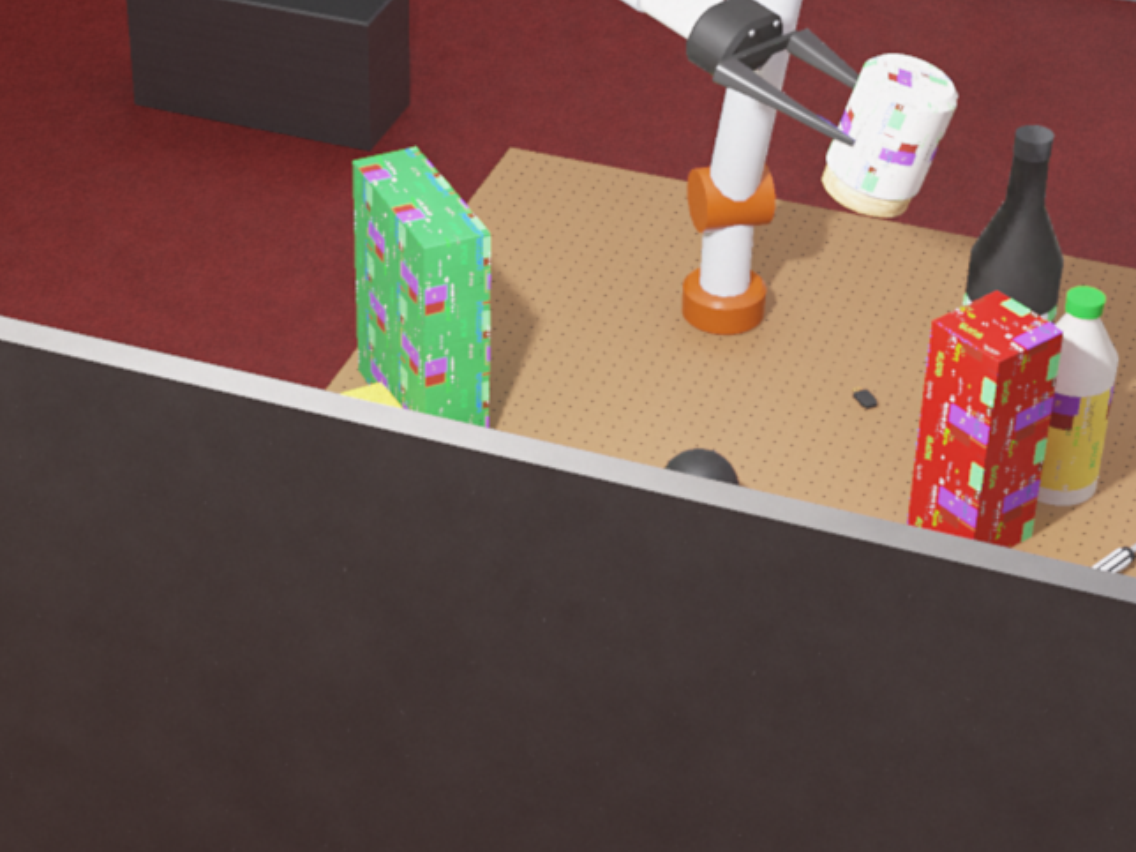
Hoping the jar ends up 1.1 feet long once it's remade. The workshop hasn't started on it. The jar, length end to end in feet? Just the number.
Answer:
0.4
